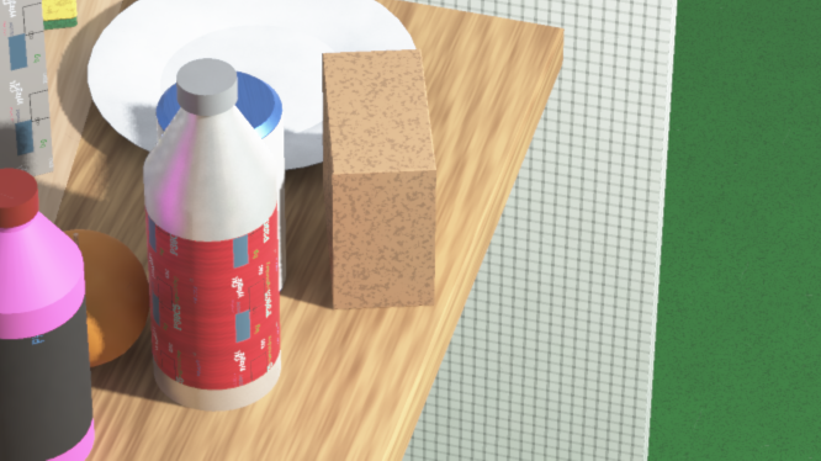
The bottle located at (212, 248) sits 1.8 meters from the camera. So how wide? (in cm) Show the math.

Depth ≈ 180.0 cm (your figure)
Endpoints: (147, 237), (278, 231)
Size in pixels = sqrt((278 - 147)^2 + (237 - 231)^2) = 131 px
Focal length ≈ 3480 px
True size = depth * size in pixels / focal length = 180.0 * 131 / 3480 = 6.8 cm
